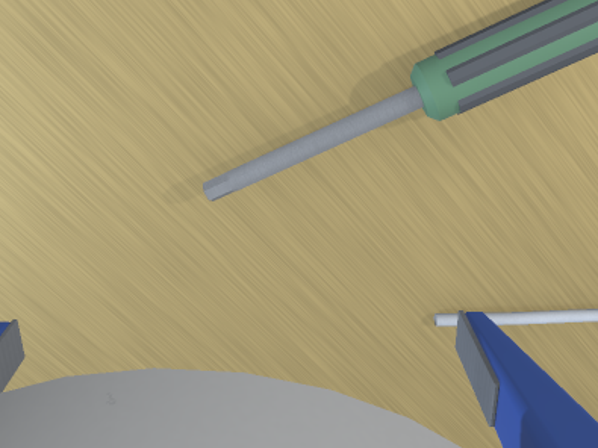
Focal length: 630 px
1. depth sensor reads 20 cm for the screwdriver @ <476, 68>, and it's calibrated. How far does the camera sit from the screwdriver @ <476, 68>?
20 cm.
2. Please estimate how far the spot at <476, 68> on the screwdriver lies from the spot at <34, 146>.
~16 cm.
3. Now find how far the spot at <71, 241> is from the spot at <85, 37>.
~8 cm.
